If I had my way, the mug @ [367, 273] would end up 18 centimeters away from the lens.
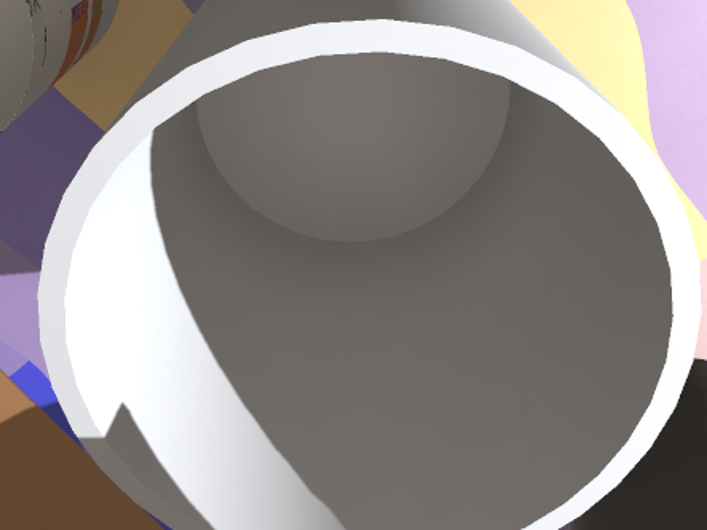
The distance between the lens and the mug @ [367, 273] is 18.1 centimeters.
